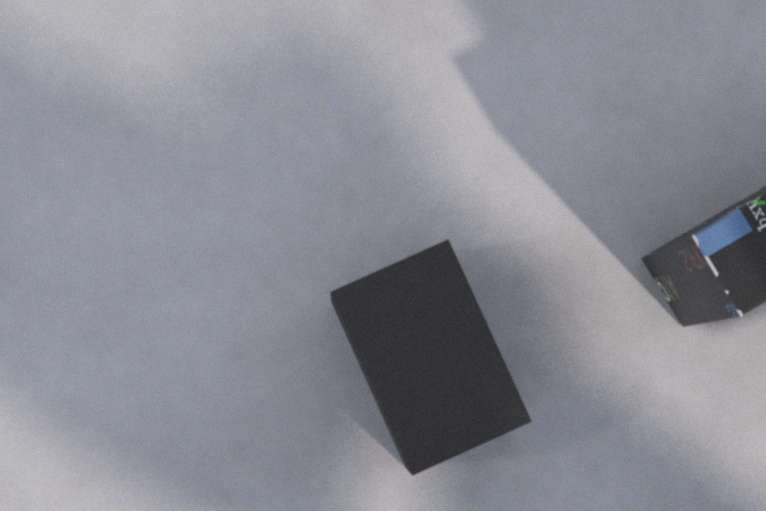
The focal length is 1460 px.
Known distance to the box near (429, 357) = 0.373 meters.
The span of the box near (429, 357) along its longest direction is 0.051 meters.
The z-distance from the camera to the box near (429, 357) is 0.373 meters.
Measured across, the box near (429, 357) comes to 0.034 meters.
